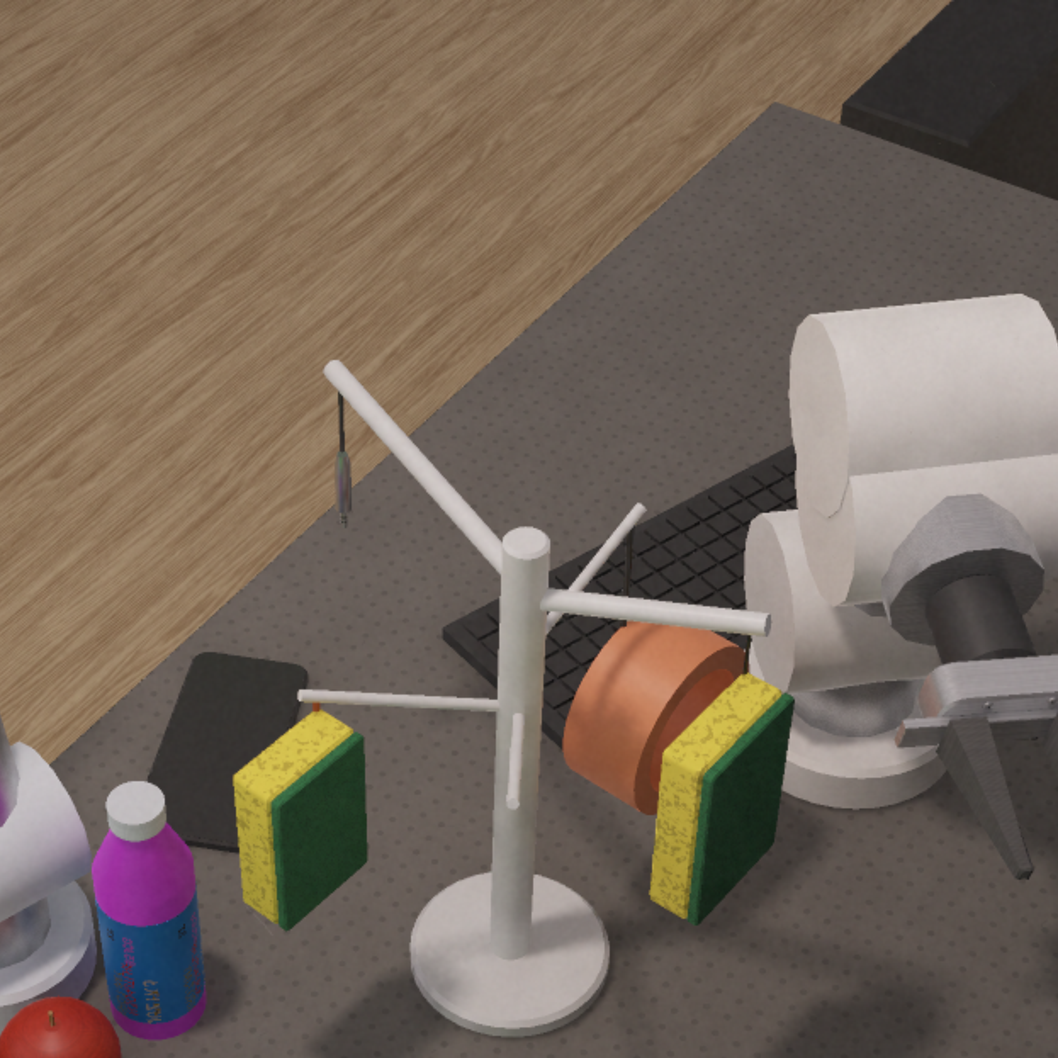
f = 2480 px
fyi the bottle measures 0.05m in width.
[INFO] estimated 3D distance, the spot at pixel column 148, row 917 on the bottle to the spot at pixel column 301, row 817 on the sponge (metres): 0.13
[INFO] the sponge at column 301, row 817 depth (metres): 1.17
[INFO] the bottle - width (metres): 0.05
